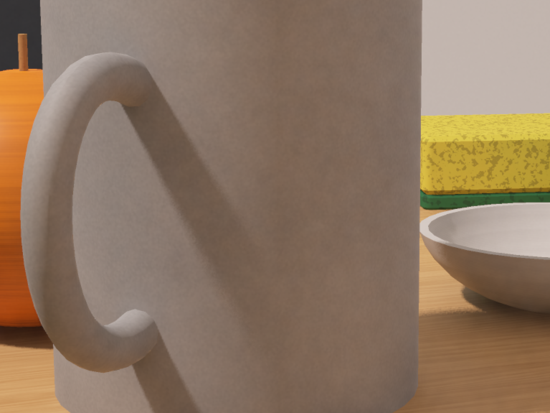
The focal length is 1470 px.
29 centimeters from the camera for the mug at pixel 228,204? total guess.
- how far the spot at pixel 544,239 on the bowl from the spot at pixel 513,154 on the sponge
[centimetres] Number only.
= 11.4
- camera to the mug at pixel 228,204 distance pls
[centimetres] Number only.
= 31.2
